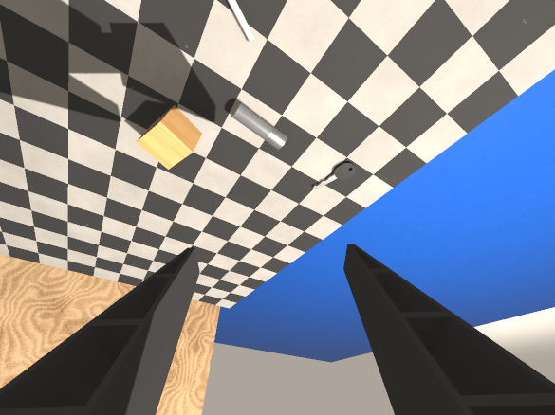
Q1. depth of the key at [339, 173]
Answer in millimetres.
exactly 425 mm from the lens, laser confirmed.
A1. 425 mm.

